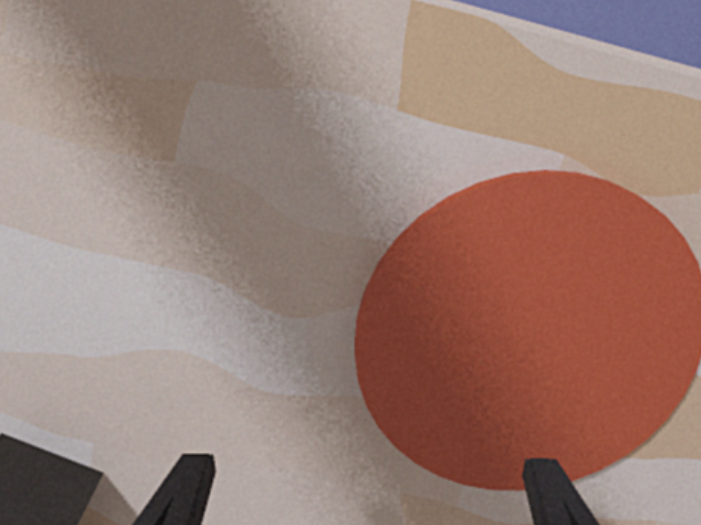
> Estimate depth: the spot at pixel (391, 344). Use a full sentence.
The spot at pixel (391, 344) sits 16.7 centimetres from the camera.
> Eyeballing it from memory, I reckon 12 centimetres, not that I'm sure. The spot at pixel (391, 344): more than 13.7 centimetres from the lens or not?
Yes
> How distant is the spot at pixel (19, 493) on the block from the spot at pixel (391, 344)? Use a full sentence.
The 3D distance between the spot at pixel (19, 493) on the block and the spot at pixel (391, 344) comes to 9.9 centimetres.
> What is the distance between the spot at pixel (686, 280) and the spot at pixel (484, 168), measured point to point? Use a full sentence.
A straight line from the spot at pixel (686, 280) to the spot at pixel (484, 168) would be 6 centimetres long.
